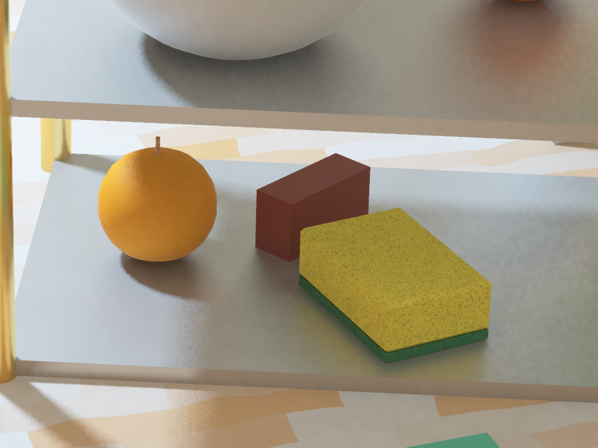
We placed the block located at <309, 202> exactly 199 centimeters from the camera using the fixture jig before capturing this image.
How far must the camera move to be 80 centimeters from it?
119 centimeters
